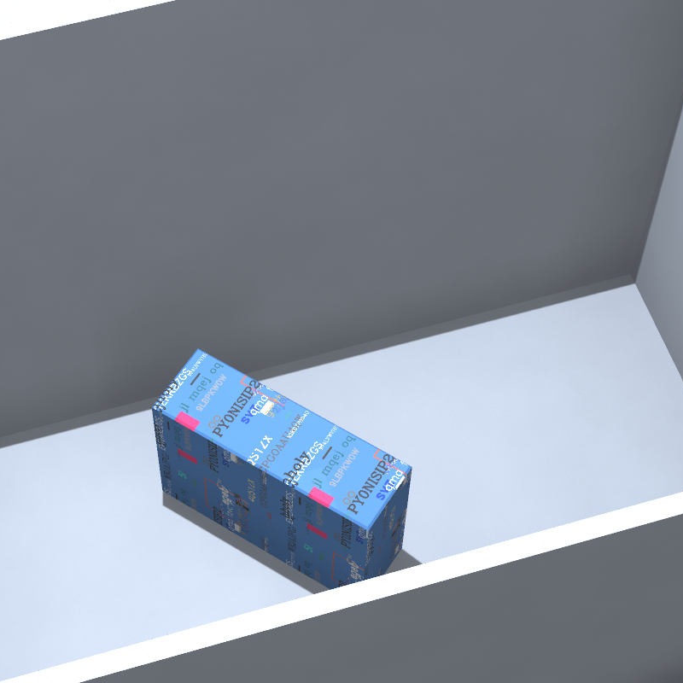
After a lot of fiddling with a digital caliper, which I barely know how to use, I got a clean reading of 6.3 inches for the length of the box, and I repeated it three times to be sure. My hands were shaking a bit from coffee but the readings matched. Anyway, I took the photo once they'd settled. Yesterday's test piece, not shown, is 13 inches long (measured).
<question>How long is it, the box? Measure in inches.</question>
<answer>6.3 inches</answer>
